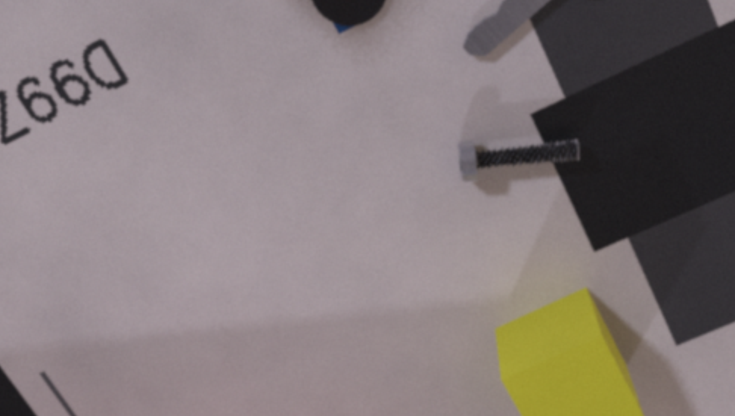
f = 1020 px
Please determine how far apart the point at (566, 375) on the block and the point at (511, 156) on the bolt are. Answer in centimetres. Looks like 6.2 centimeters.
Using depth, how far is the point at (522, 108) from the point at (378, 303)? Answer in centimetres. Straight line: 7.3 centimeters.
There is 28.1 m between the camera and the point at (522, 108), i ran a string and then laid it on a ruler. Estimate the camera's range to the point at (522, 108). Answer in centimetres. Roughly 28.1 centimeters. The 28.1 m figure must have the wrong number or unit.
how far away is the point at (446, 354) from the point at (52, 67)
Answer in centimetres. My estimate is 14 centimeters.
